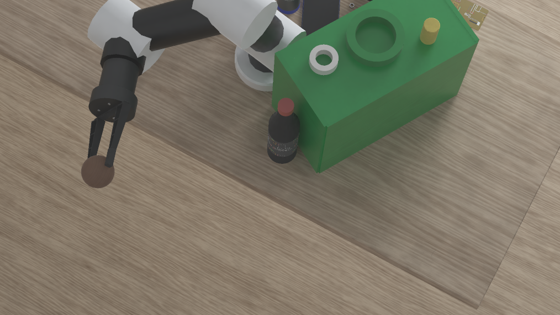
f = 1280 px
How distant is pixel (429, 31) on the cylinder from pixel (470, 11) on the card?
about 0.38 m
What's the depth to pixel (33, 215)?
about 3.25 m
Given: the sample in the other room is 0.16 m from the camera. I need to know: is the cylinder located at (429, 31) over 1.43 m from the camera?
yes
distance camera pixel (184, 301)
about 3.19 m
